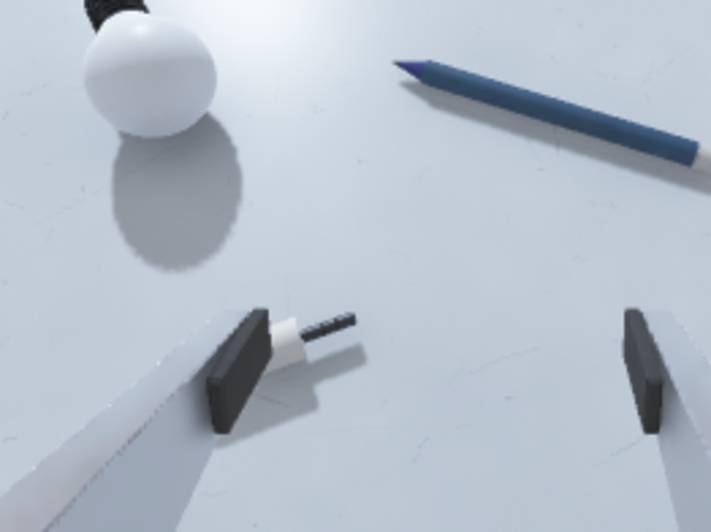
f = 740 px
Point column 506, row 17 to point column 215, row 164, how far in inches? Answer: 4.4 inches
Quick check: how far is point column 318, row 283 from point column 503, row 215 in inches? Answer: 2.2 inches
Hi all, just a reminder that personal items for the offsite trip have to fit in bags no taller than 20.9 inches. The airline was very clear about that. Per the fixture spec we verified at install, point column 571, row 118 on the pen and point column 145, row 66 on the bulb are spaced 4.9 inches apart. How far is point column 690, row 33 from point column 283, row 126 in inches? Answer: 5.9 inches
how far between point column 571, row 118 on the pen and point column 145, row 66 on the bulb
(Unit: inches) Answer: 4.9 inches
